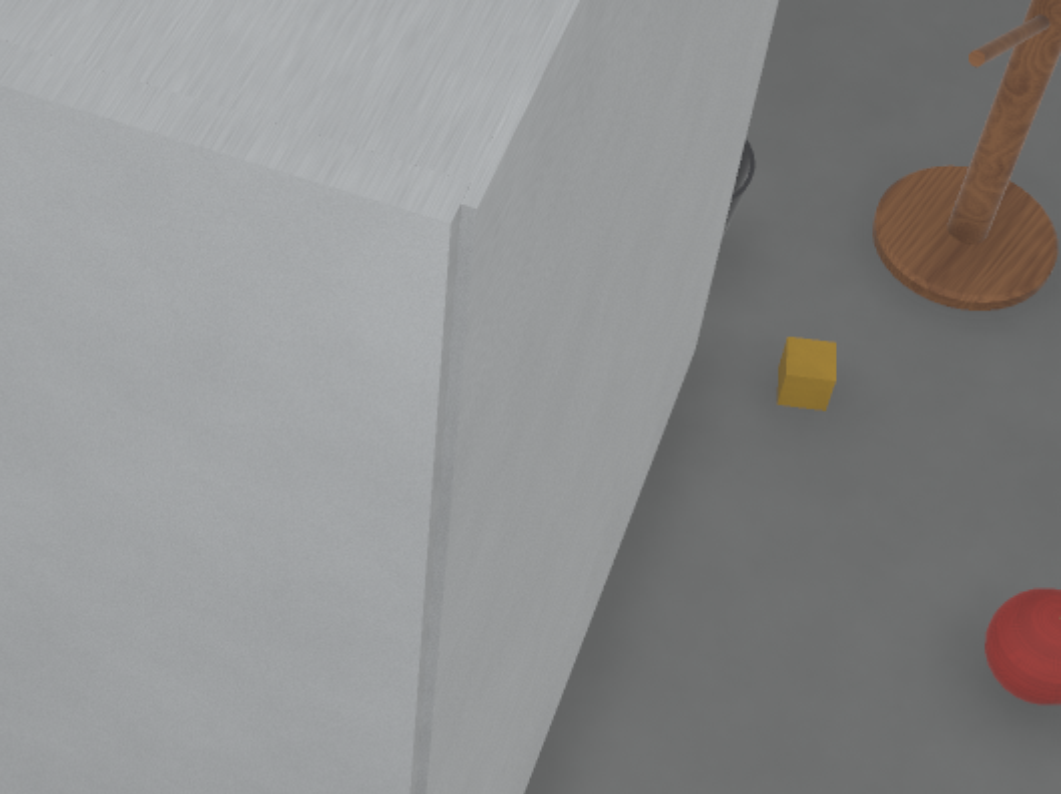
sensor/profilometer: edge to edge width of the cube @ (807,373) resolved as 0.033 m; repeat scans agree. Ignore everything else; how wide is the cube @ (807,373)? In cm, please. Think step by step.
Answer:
Physical span ≈ 3.3 cm (from the question)
Answer: 3.3 cm
